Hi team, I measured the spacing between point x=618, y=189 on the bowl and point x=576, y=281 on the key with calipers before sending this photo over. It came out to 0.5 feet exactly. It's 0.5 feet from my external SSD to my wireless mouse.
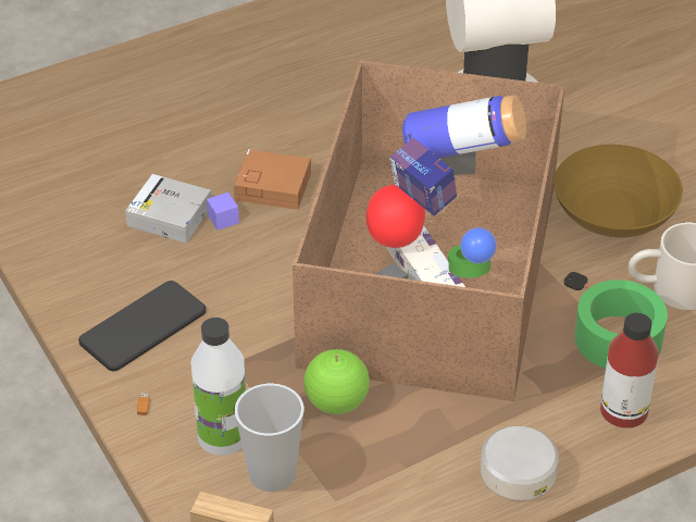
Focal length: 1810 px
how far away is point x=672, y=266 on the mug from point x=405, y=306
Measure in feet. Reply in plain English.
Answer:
1 foot
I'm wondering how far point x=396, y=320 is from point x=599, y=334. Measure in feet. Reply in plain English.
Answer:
0.7 feet
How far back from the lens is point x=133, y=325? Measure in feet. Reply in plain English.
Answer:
The depth is 6 feet.
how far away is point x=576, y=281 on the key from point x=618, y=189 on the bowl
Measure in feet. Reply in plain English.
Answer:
The stated value is 0.5 feet.
